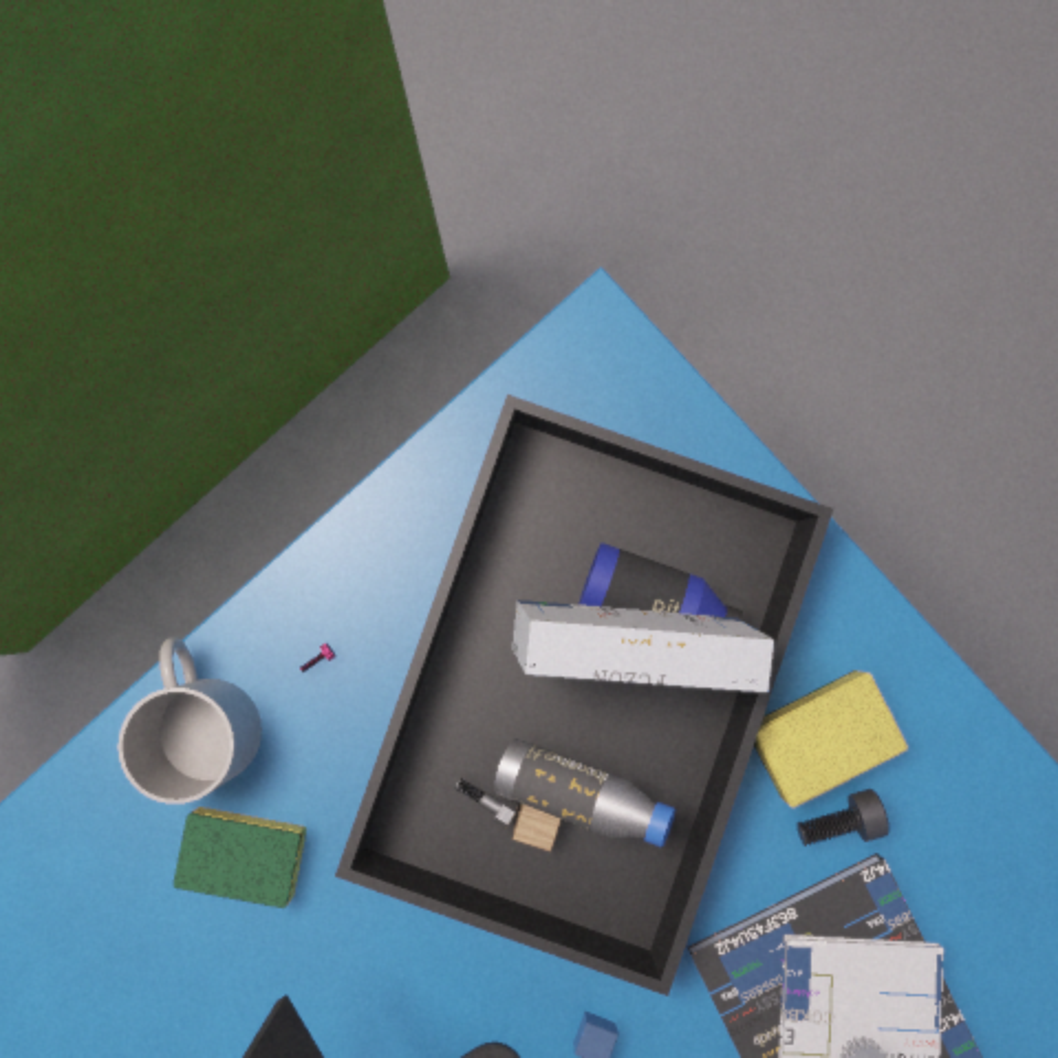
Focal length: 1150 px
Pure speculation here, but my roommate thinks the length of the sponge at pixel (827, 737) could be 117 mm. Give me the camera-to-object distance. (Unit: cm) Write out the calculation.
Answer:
Actual size ≈ 10.6 cm
Endpoints: (765, 767), (887, 706)
Size in the image = √((887 − 765)² + (767 − 706)²) = 136 px
Depth = focal length × actual size ÷ size in the image = 1150 × 10.6 ÷ 136 = 89.6 cm
